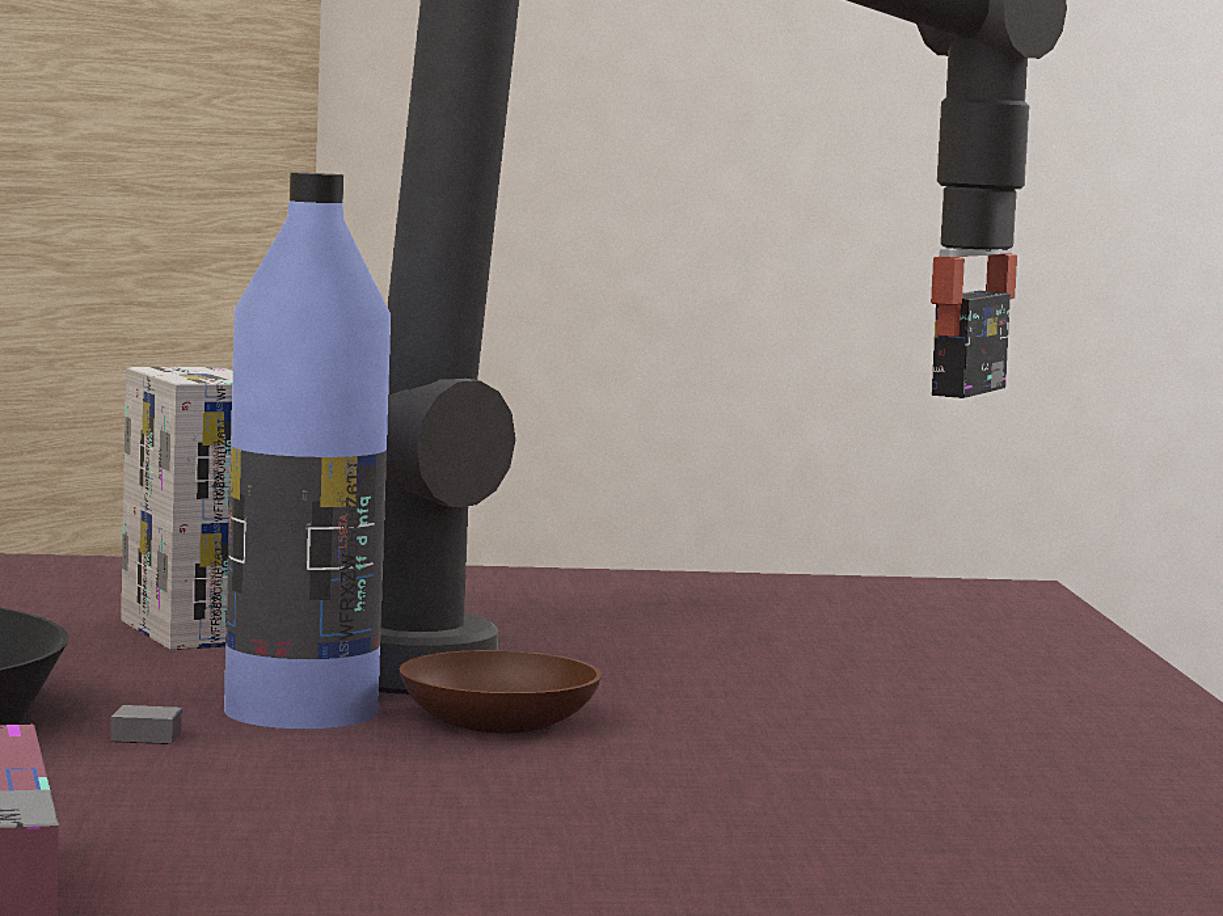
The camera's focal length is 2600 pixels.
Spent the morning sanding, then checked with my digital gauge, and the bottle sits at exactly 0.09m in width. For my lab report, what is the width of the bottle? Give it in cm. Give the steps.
True size = 9.0 cm, as given
So the width is 9.0 cm.
